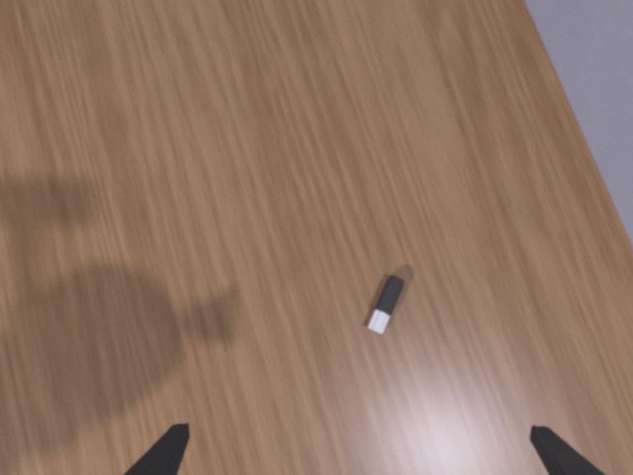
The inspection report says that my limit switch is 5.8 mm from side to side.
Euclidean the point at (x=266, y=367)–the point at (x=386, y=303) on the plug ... 105 mm.
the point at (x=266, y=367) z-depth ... 396 mm.
